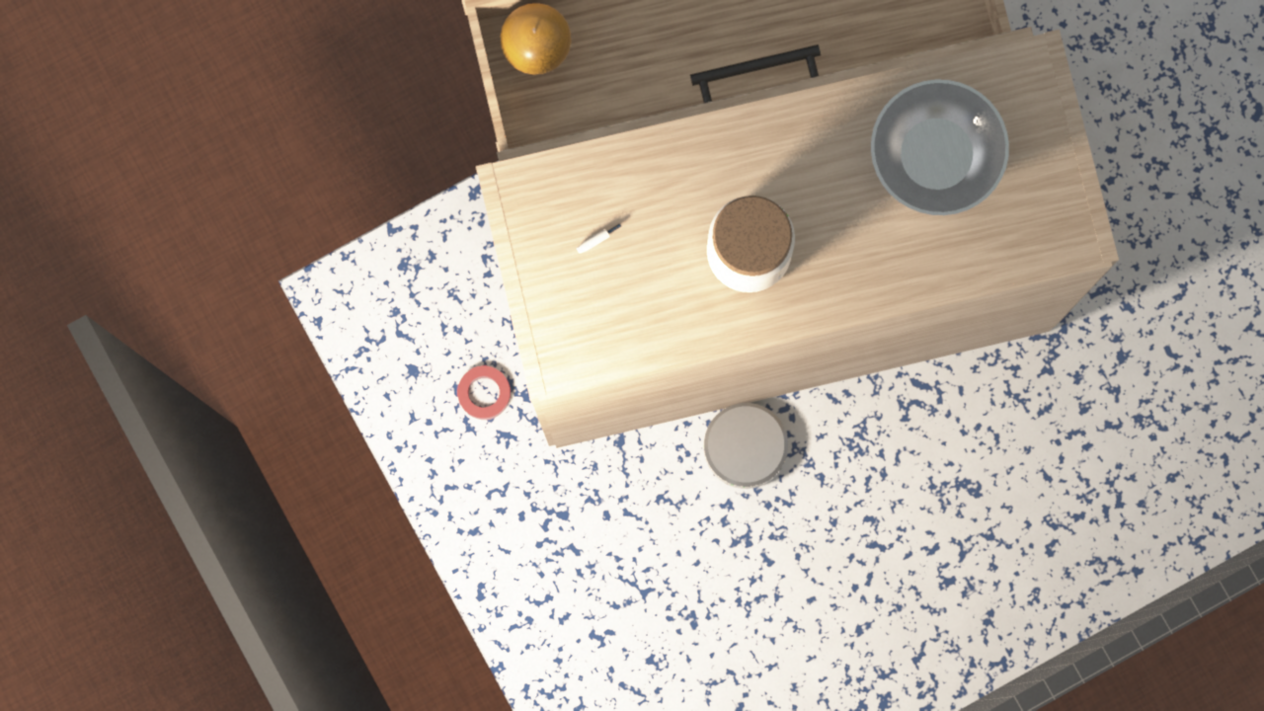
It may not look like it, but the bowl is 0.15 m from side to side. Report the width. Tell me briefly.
0.15 m
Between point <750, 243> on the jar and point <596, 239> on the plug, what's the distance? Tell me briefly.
0.2 m
